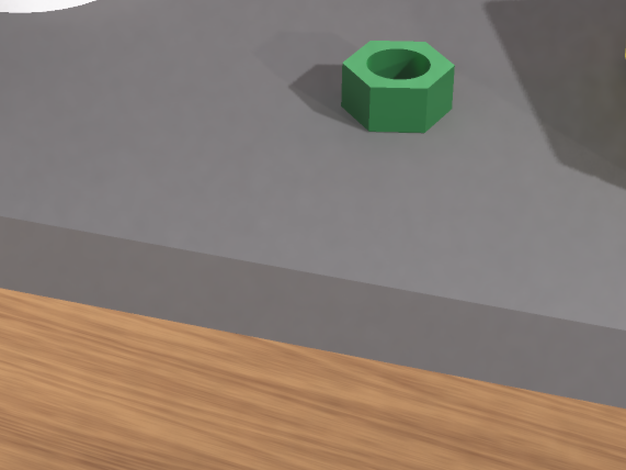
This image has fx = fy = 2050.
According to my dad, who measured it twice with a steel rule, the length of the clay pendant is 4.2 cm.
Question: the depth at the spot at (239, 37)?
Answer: About 43.9 cm.

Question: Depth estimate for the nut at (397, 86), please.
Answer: About 40.1 cm.

